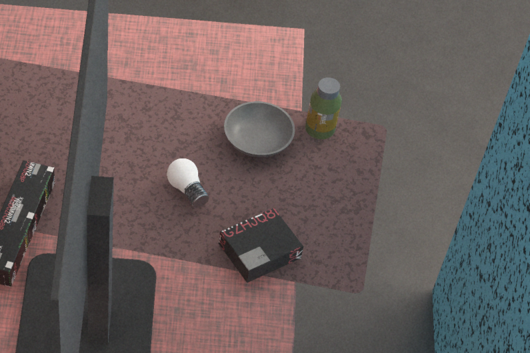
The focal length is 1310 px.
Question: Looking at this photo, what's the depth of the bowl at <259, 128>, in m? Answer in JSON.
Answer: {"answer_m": 1.87}

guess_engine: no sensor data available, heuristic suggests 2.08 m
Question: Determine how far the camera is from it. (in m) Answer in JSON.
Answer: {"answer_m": 1.87}

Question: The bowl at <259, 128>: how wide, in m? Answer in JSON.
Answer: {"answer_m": 0.1}

